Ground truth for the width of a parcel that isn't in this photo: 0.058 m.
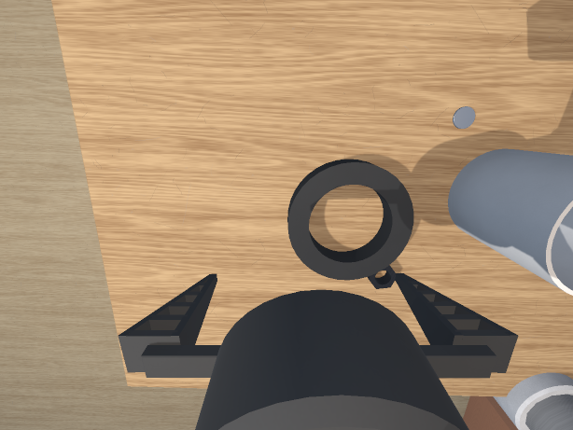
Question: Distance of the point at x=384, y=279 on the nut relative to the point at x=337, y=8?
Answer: approx 0.251 m

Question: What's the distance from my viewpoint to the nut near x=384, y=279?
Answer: About 0.285 m from the camera.

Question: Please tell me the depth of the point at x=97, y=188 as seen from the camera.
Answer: Around 0.258 m.

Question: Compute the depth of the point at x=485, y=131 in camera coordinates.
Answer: 0.244 m from the camera.

